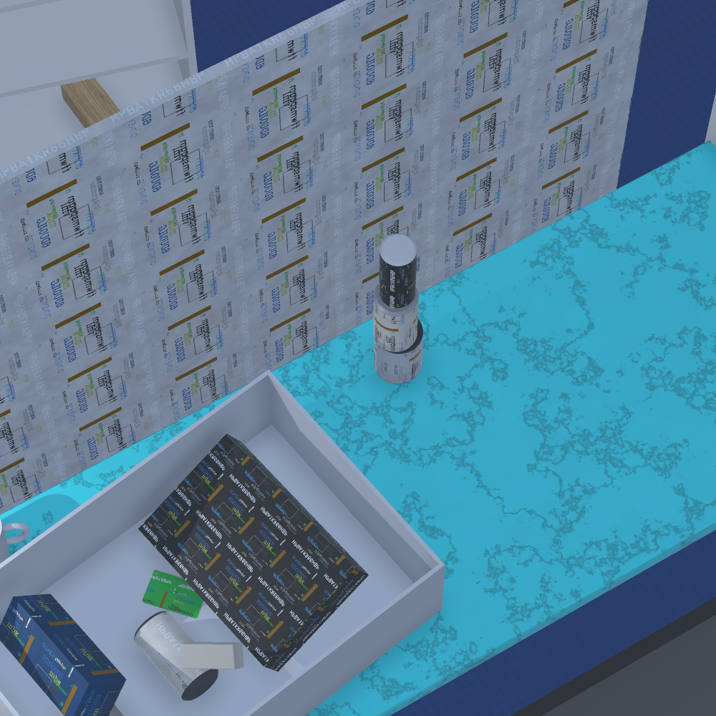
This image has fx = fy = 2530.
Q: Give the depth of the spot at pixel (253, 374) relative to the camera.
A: about 442 centimeters
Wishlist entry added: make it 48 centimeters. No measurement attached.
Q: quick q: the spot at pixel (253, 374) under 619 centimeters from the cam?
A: yes
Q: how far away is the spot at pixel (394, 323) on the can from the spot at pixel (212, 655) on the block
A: about 55 centimeters
